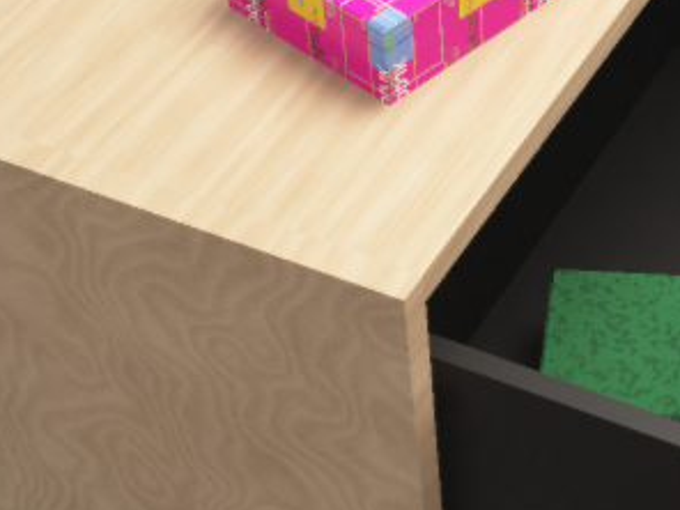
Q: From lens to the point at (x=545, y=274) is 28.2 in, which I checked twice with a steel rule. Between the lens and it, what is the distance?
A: 28.2 in.
